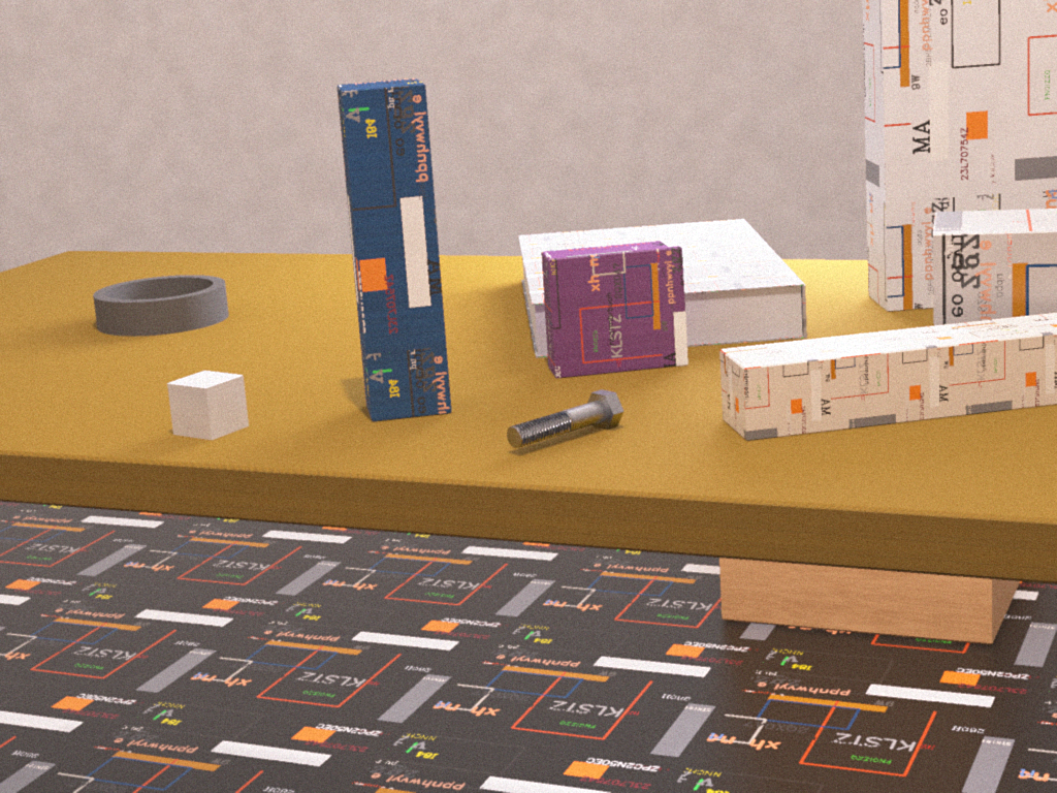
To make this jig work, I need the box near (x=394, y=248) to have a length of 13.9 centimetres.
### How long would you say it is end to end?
Approx. 18.3 centimetres.

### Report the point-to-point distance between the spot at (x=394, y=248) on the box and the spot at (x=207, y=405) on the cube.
Approx. 13.2 centimetres.

